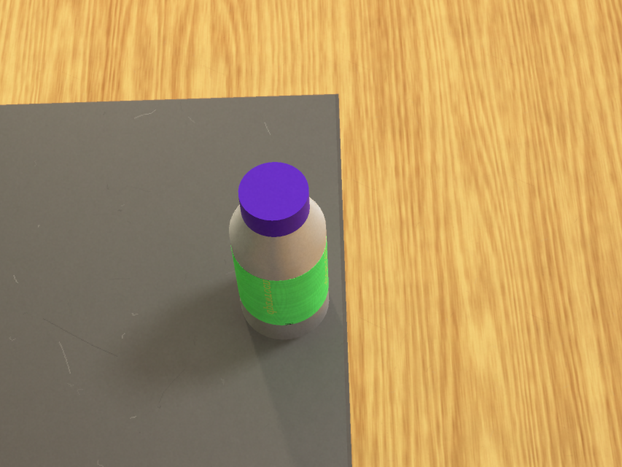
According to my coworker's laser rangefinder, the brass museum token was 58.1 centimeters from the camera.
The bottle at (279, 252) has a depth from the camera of 51.4 centimeters.
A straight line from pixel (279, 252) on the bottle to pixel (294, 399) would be 8.2 centimeters long.
